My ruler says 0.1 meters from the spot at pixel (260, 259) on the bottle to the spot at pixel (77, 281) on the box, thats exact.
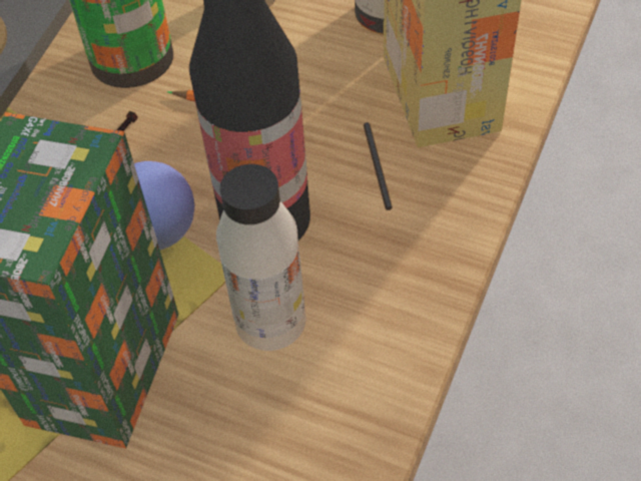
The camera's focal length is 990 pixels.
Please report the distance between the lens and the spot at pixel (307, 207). 0.606 meters.
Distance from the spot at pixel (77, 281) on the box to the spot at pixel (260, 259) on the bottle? 0.1 meters.
